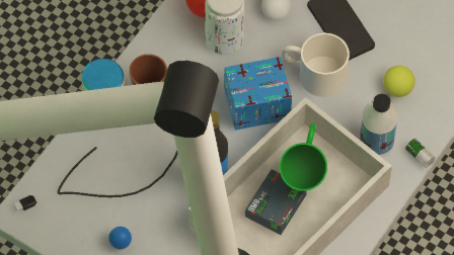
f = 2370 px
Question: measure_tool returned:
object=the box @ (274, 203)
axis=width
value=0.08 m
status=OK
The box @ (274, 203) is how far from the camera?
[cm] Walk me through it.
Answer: Actual size ≈ 8.0 cm (from the question)
Edge pixels: (256, 191), (293, 214)
Size in pixels = sqrt((293 - 256)^2 + (214 - 191)^2) = 44 px
Depth = focal length * actual size / size in pixels = 2370 * 8.0 / 44 = 430.9 cm
